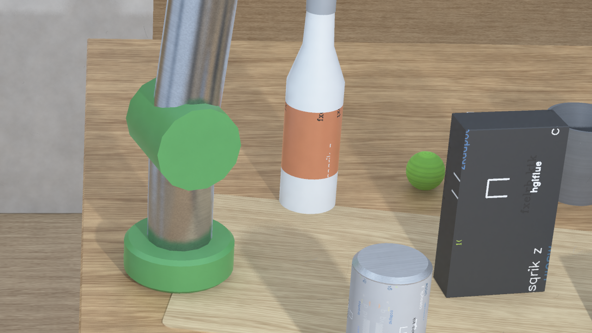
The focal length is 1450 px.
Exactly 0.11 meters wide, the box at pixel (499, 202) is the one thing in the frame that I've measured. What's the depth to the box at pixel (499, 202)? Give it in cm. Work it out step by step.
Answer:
Real size = 11.0 cm (from the question)
Opposite edges: (442, 197), (556, 210)
Size in the image = sqrt((556 - 442)**2 + (210 - 197)**2) = 115 px
Depth = focal length * real size / size in the image = 1450 * 11.0 / 115 = 138.7 cm
